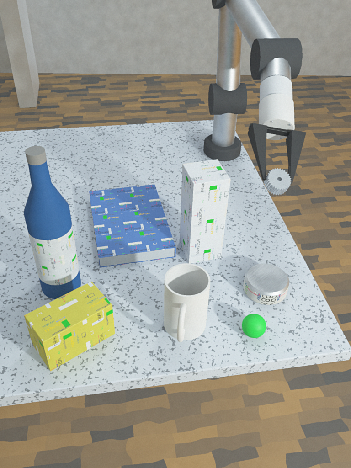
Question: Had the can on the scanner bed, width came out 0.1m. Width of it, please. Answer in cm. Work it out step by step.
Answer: Real size ~ 10.0 cm (from the question)
Answer: 10.0 cm
